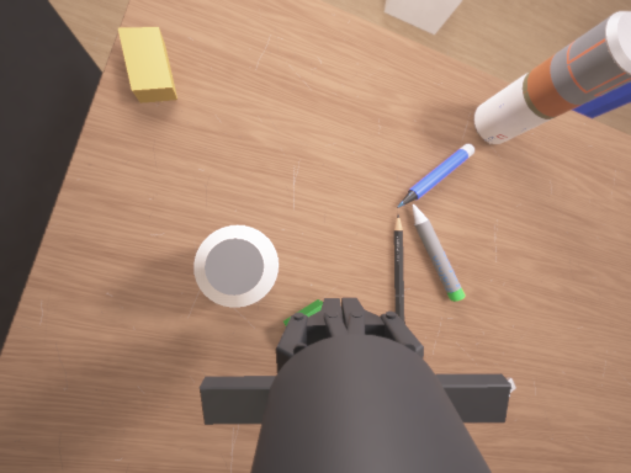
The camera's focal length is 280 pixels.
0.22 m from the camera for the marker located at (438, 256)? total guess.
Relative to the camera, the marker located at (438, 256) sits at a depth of 0.288 m.
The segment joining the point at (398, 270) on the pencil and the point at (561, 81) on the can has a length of 0.217 m.
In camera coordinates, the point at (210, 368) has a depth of 0.239 m.
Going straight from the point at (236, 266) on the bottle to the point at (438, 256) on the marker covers 0.222 m.
